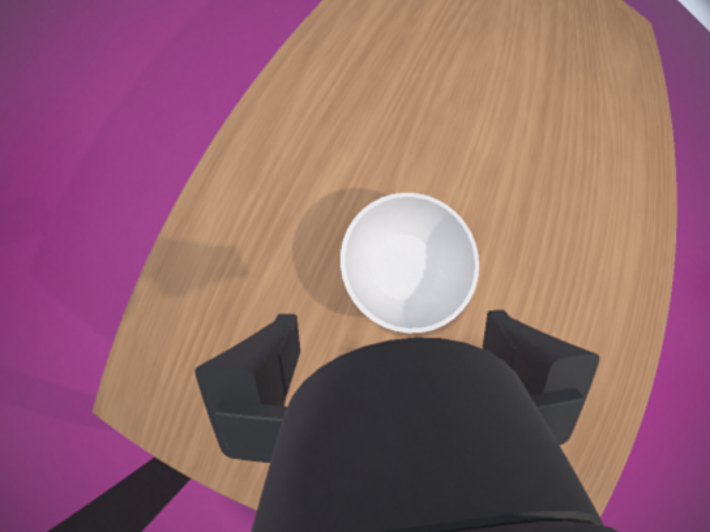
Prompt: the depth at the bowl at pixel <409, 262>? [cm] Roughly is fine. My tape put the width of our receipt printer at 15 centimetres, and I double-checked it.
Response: 25 centimetres.

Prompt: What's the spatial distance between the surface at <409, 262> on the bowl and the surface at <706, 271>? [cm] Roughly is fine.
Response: Roughly 202 centimetres.

